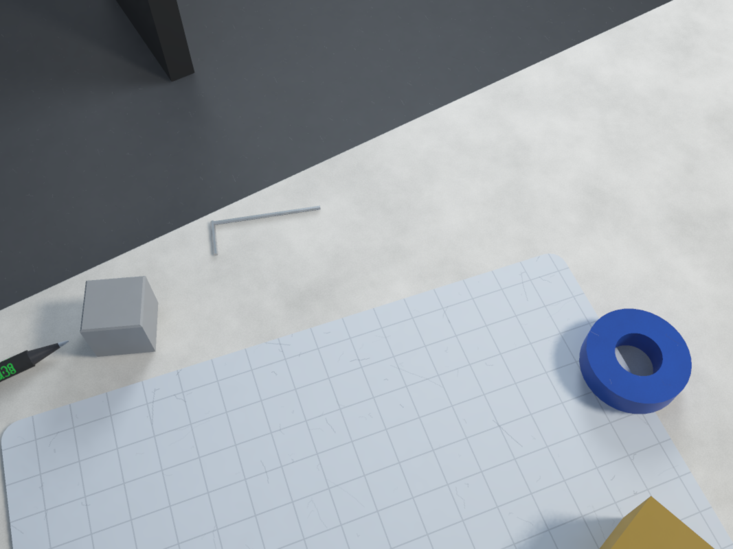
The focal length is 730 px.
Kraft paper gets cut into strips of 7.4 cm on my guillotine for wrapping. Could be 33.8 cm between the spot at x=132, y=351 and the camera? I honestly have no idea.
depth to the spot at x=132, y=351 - 50.2 cm
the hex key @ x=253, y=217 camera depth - 56.6 cm
